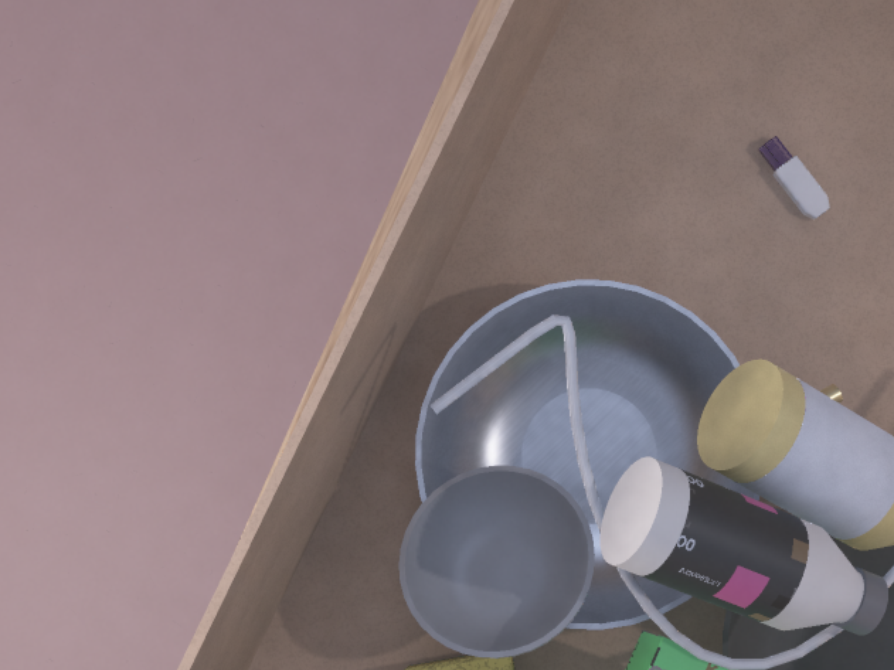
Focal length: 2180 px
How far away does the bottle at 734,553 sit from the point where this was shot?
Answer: 988 mm.
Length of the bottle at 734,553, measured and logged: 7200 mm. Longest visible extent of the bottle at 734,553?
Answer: About 144 mm, going by the photo. Is 7200 mm a typo?
